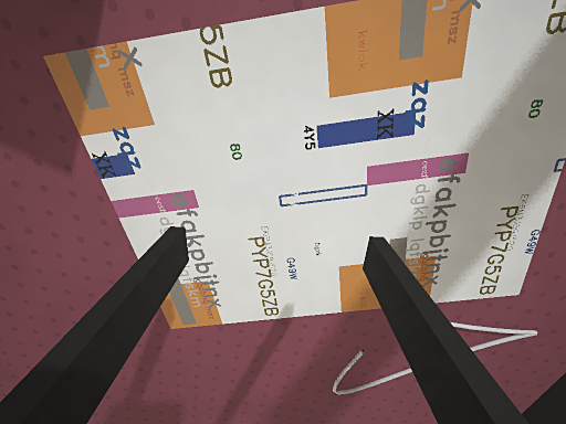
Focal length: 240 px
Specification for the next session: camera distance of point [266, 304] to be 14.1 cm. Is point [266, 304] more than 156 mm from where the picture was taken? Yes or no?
Yes.

